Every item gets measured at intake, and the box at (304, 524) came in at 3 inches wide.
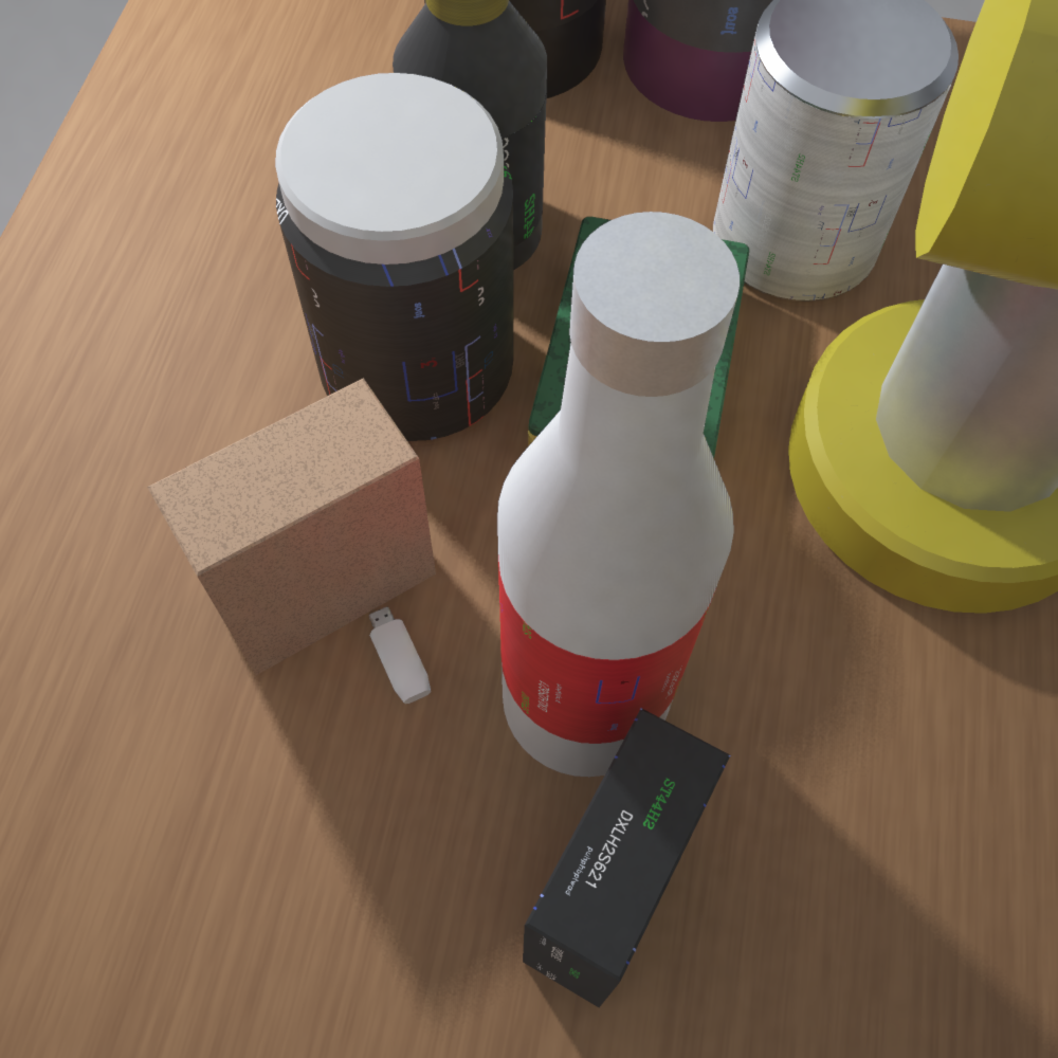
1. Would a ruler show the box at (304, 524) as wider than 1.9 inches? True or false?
True.
